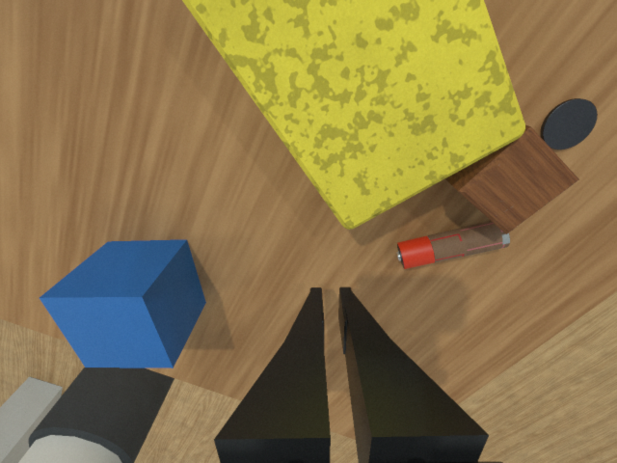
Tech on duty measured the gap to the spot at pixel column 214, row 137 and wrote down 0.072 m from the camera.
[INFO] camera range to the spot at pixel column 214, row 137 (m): 0.072
